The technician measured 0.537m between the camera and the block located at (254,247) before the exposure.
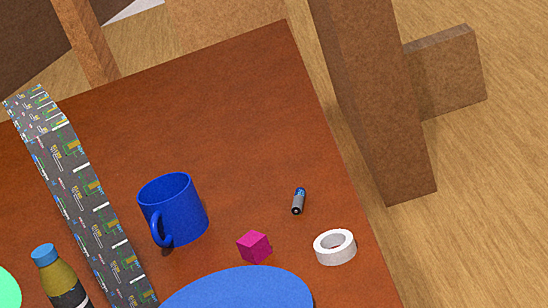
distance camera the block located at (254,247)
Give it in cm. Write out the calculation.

Depth = 53.7 cm (given)
Answer: 53.7 cm
